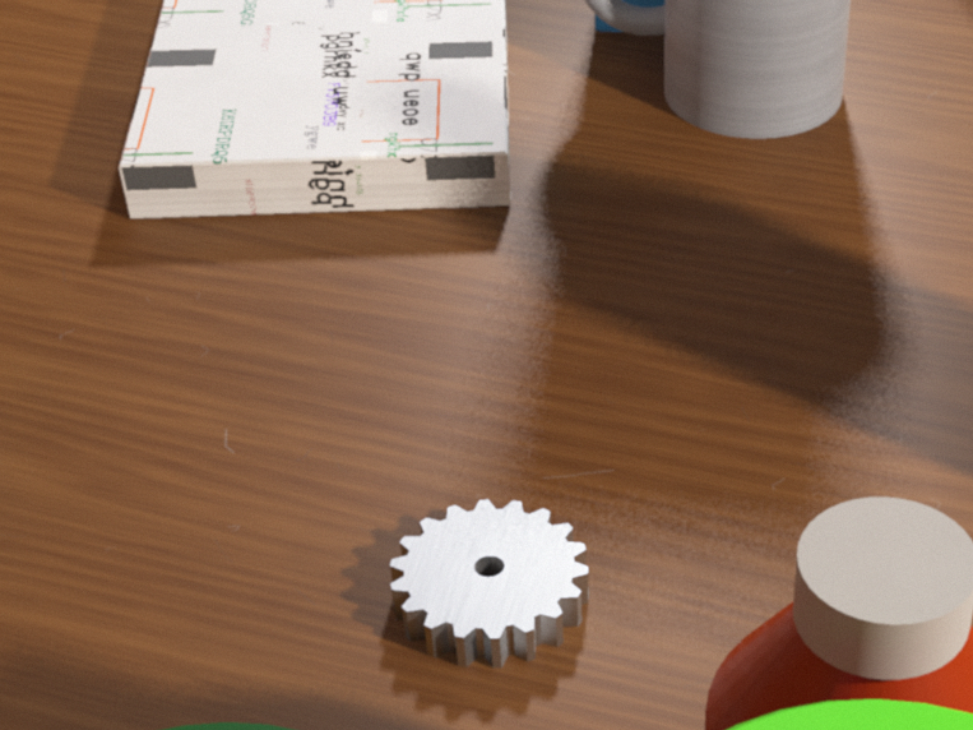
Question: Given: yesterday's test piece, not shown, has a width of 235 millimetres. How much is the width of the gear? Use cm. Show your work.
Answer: Depth: about 46.1 cm
Opposite edges: (390, 584), (588, 584)
Size in pixels = 588 - 390 = 198 px
Focal length: about 1800 px
Physical size = depth * size in pixels / focal length = 46.1 * 198 / 1800 = 5.1 cm
